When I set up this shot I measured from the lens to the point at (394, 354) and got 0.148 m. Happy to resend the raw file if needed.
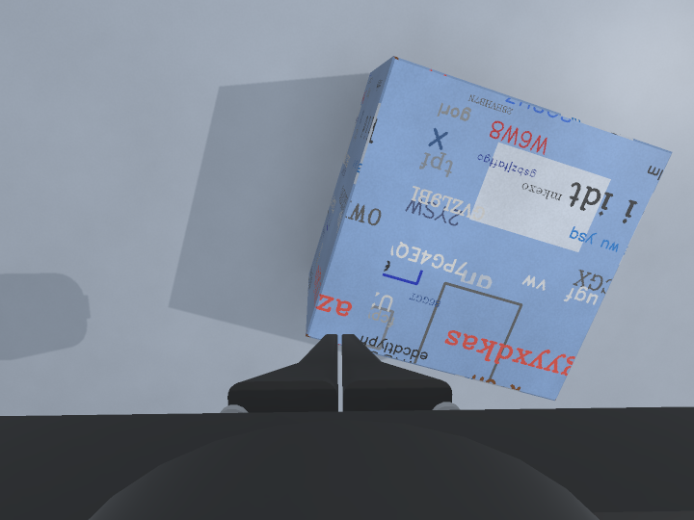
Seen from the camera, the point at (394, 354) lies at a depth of 0.148 m.
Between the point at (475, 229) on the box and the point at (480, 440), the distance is 0.095 m.
